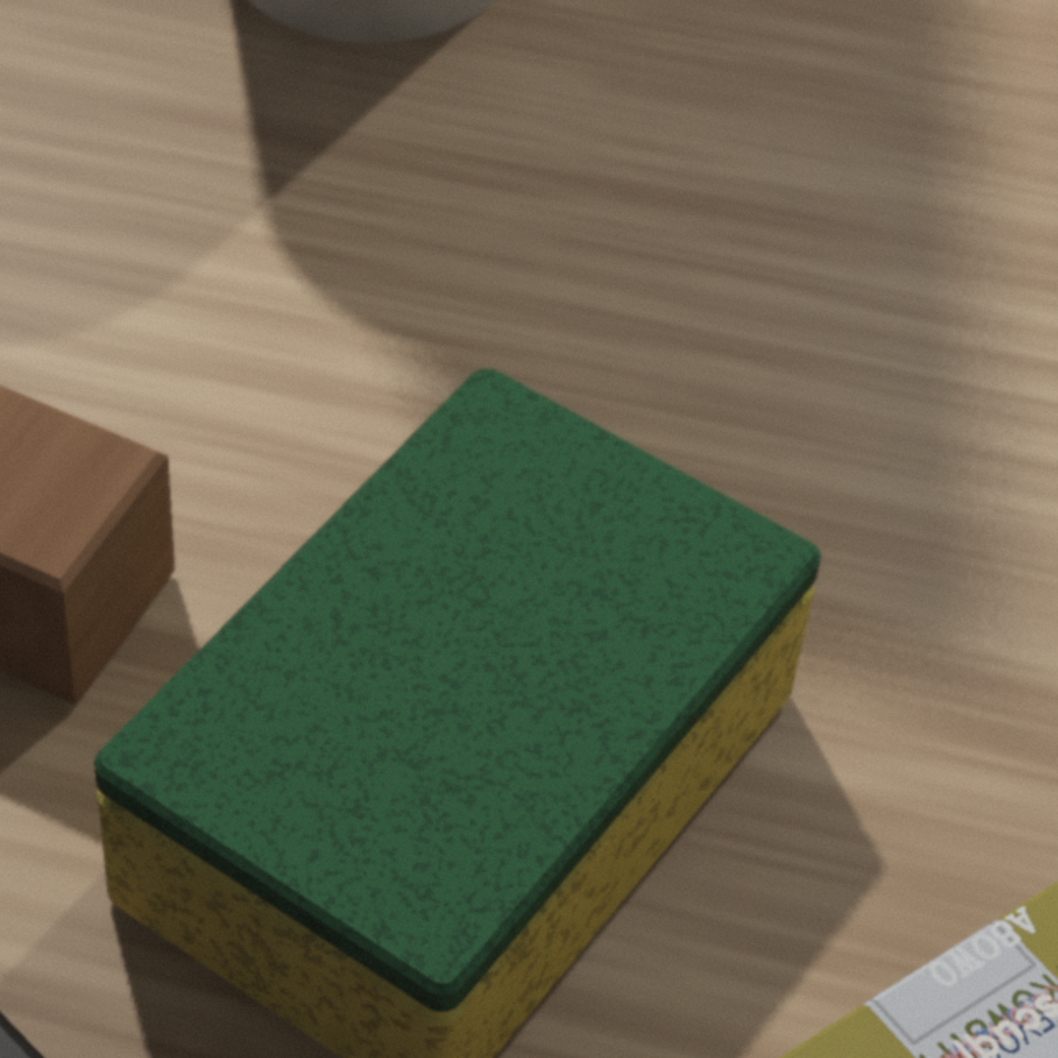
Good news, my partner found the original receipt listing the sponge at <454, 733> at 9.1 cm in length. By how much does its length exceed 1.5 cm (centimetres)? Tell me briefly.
It works out to 7.6 cm.
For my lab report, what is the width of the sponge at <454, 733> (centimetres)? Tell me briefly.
6.3 cm
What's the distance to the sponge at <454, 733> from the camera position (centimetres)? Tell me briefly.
Depth: 36.8 cm.
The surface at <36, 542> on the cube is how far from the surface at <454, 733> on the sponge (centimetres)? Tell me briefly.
Straight line: 6.6 cm.
